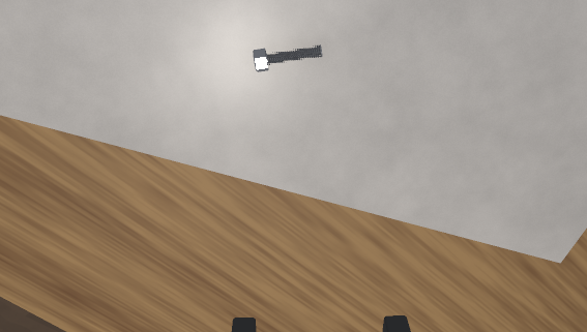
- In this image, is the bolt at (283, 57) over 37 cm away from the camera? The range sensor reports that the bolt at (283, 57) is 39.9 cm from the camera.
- Yes.
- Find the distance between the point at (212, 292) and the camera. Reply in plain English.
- The range from the camera to the point at (212, 292) is 52.1 cm.
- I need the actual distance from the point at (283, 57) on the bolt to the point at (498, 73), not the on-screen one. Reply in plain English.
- As the crow flies, the point at (283, 57) on the bolt to the point at (498, 73) is 17.6 cm.
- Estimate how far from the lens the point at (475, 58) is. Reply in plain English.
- The distance between the lens and the point at (475, 58) is 41.9 cm.
